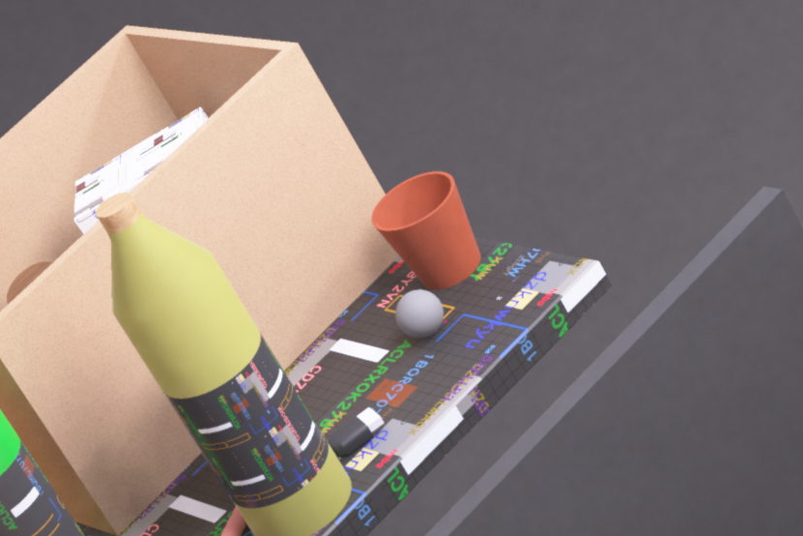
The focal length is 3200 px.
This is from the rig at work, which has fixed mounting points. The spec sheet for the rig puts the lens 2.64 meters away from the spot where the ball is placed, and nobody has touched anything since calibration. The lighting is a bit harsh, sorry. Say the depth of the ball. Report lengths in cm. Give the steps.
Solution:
Distance from the camera = 264.0 cm (as stated)
So the depth is 264.0 cm.
